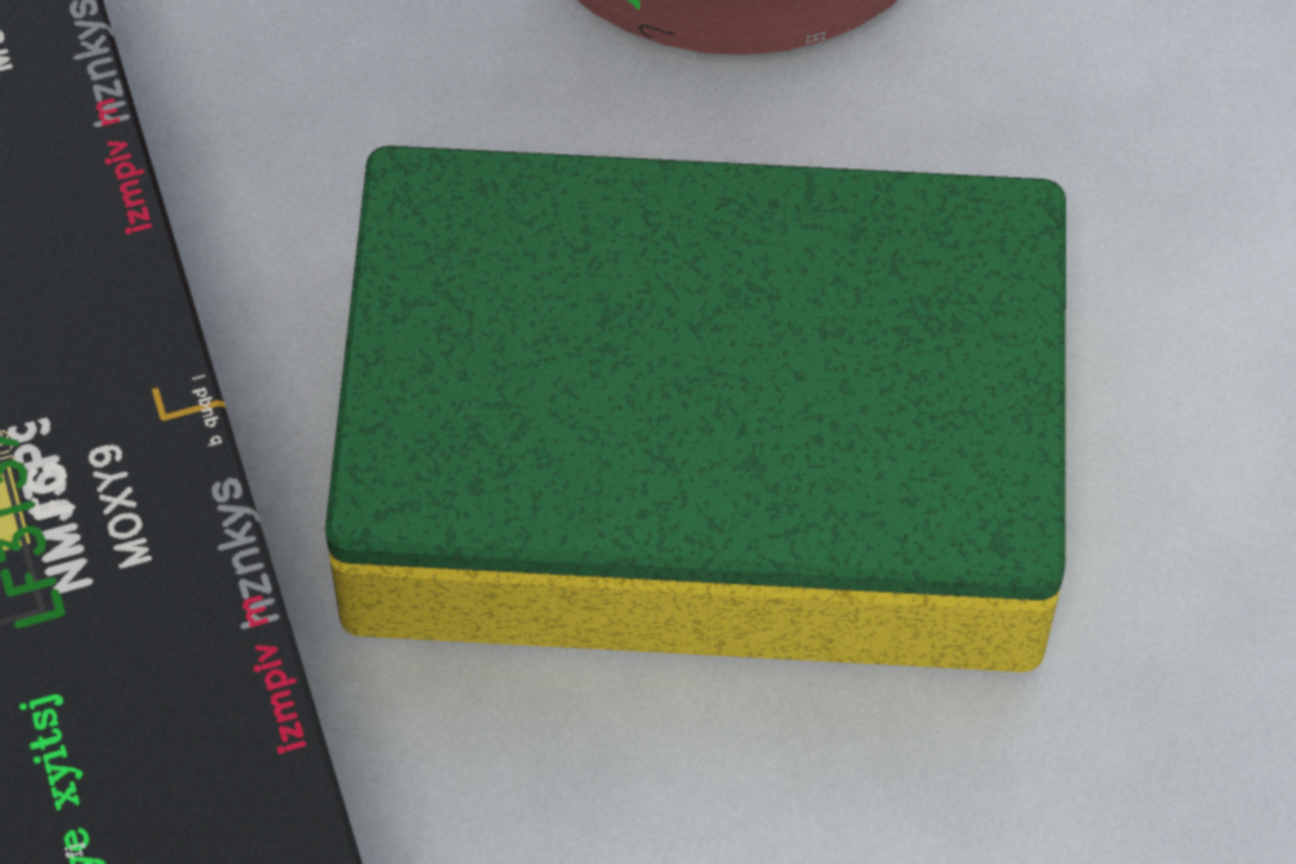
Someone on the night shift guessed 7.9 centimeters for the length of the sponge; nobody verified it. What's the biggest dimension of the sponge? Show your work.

Distance from the camera ≈ 46.5 cm
Opposite edges: (340, 390), (1065, 427)
Size in pixels = √((1065 − 340)² + (427 − 390)²) = 726 px
Focal length ≈ 3590 px
Real size = distance from the camera × size in pixels / focal length = 46.5 × 726 / 3590 = 9.4 cm
